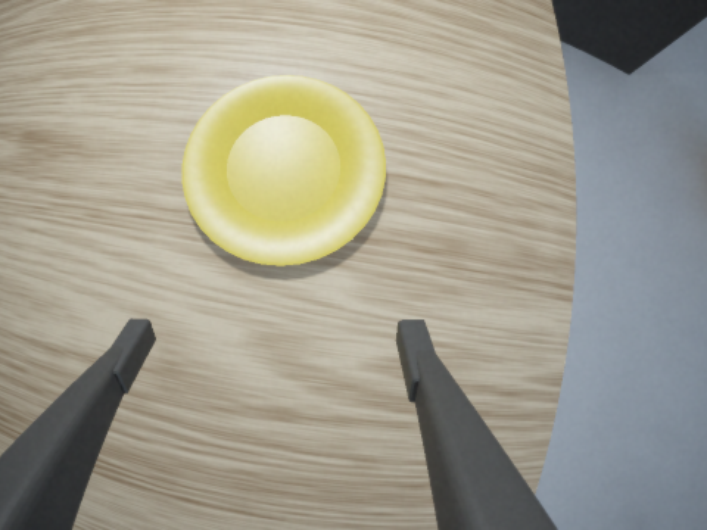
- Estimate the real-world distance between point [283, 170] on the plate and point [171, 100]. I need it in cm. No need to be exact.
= 14
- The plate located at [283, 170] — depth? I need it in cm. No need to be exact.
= 33
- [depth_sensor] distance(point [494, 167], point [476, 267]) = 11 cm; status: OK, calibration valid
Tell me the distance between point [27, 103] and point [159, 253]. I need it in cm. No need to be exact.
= 30
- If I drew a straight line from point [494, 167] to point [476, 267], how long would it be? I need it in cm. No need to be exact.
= 11
